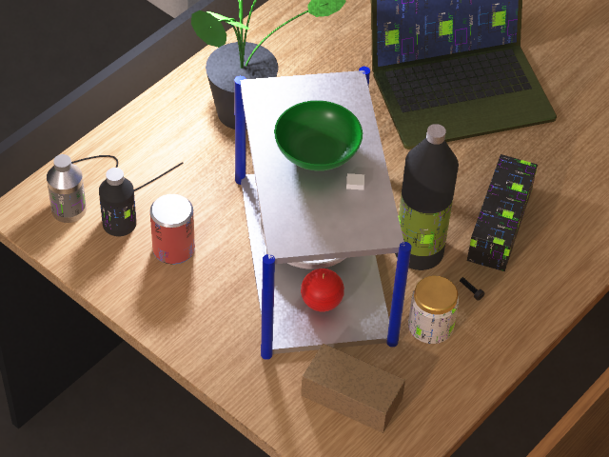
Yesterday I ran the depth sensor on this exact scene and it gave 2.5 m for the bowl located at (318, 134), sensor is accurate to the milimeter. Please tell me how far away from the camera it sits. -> 2.5 m
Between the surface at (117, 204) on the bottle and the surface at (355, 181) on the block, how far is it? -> ~0.45 m
